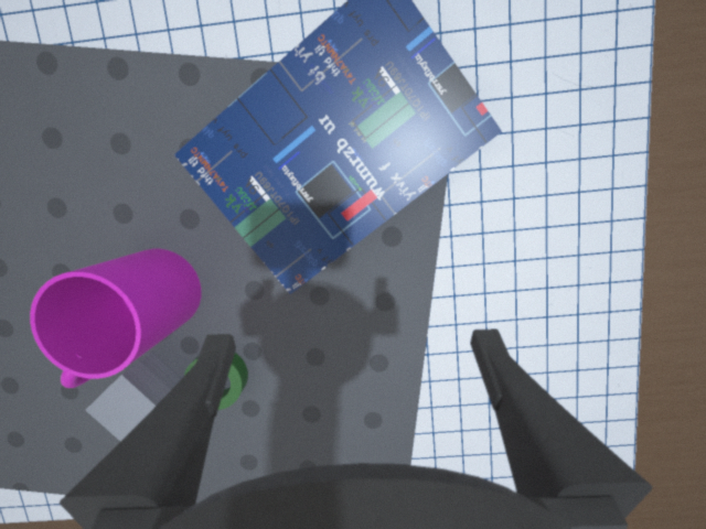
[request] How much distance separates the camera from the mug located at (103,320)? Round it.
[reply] roughly 31 centimeters
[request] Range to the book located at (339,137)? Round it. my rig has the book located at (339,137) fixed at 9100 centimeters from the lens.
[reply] That 9100 centimeters doesn't fit this picture. I'd estimate 30 centimeters.
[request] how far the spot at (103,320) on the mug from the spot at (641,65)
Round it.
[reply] roughly 46 centimeters
